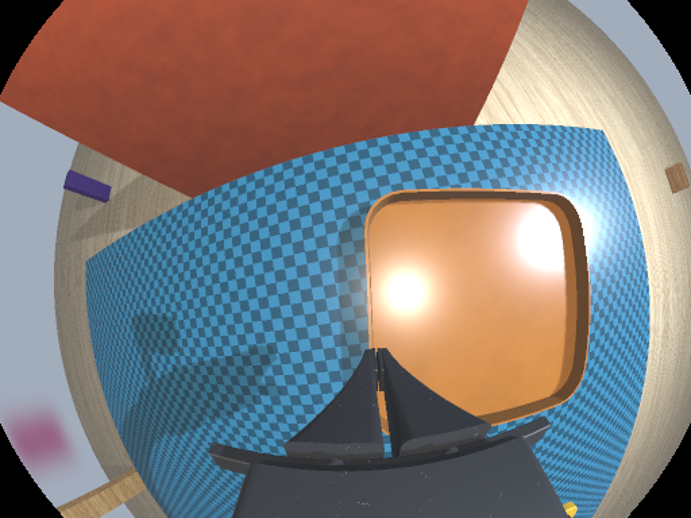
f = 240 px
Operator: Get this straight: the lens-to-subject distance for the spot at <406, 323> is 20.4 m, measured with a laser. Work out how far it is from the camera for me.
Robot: It looks closer to 20.4 centimeters, so I'd double-check that 20.4 m.
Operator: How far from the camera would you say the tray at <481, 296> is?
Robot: 19.6 centimeters
